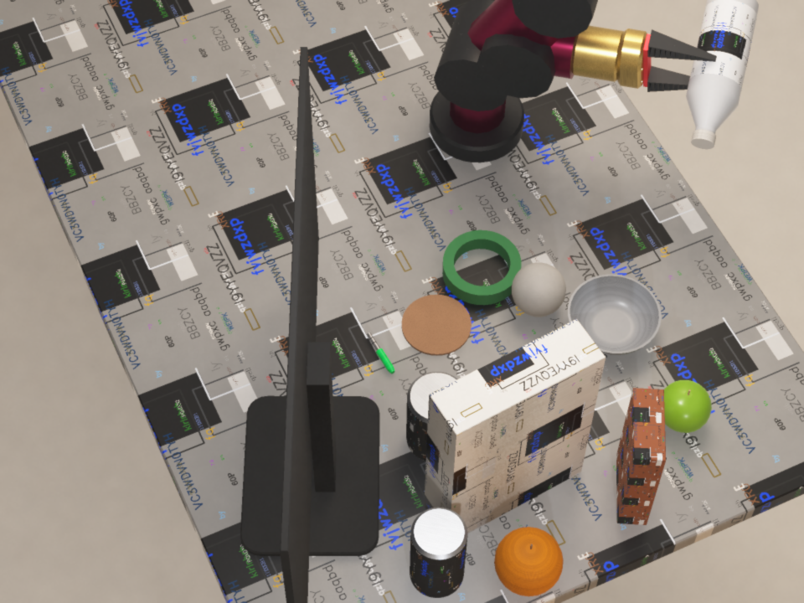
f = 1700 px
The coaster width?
~9 centimetres
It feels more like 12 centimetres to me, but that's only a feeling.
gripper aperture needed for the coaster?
~9 centimetres
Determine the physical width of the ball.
~7 centimetres
